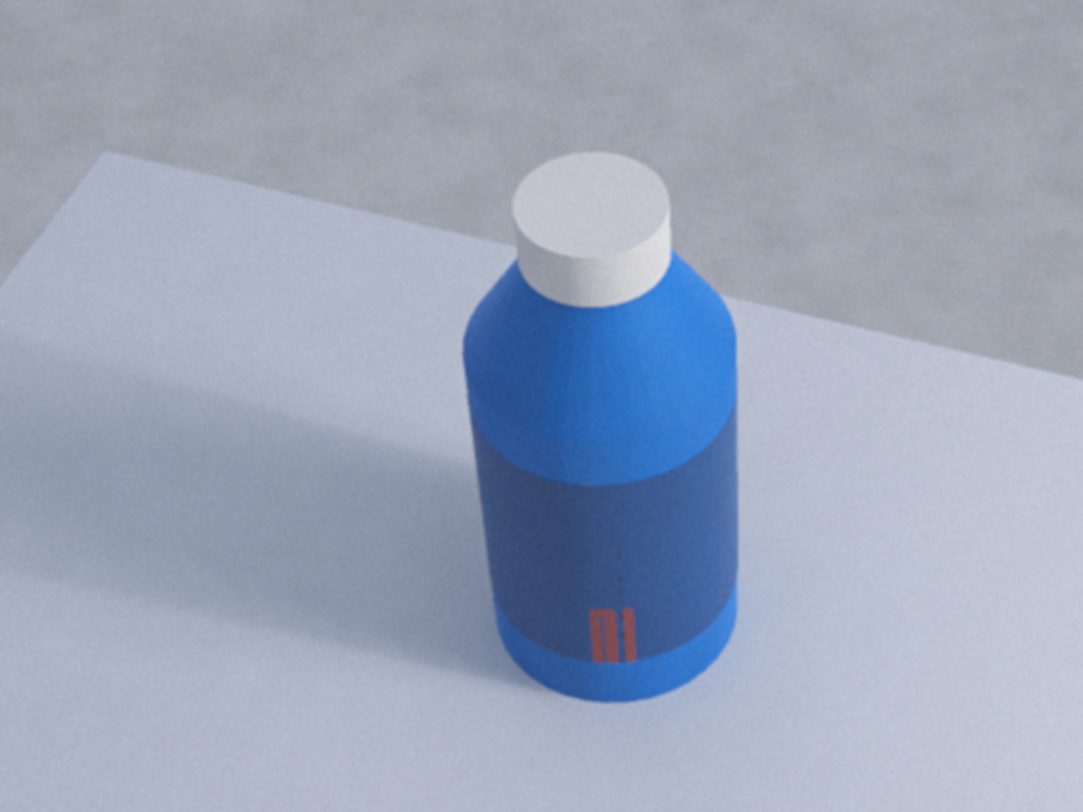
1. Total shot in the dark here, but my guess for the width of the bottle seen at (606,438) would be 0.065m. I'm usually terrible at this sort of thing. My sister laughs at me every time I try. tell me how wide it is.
0.054m
